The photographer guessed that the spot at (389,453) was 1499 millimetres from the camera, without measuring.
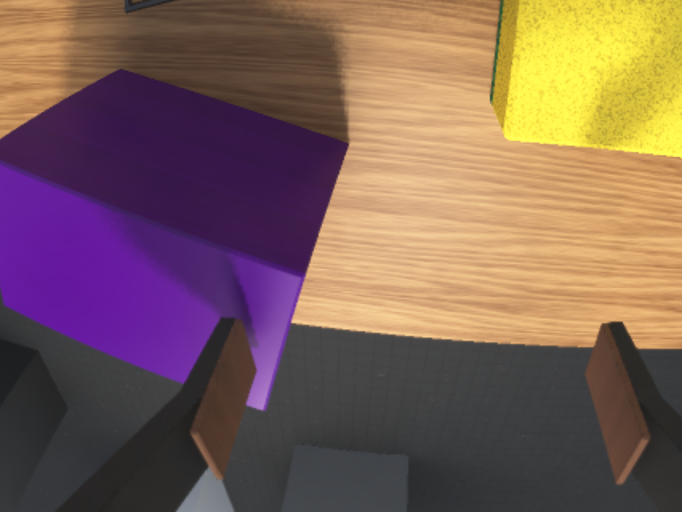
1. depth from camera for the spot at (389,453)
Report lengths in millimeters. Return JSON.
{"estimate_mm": 1508}
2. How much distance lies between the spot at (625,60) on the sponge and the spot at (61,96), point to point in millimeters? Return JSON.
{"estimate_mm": 227}
